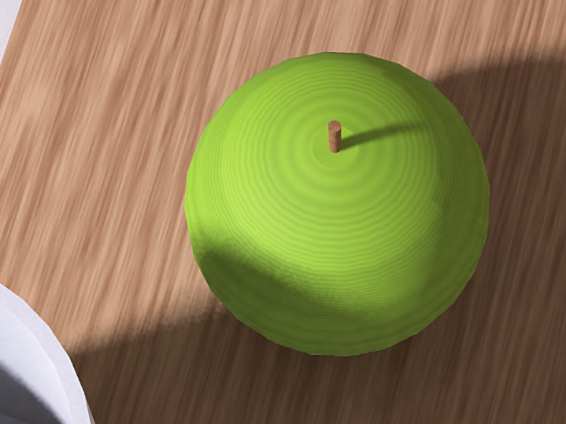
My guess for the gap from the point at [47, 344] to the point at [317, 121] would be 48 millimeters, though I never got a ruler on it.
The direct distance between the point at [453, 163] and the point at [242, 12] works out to 90 millimeters.
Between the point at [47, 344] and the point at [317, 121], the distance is 82 millimeters.
